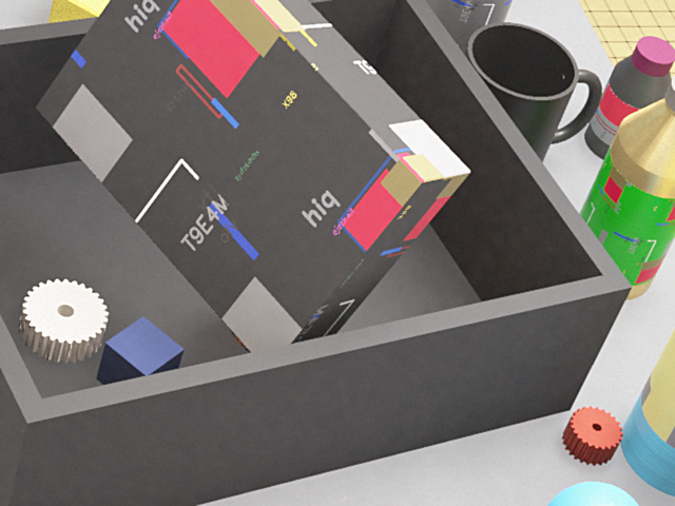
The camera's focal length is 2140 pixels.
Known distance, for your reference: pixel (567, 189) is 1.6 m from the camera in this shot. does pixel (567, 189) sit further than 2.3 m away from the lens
no

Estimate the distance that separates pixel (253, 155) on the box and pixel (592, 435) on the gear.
~0.31 m

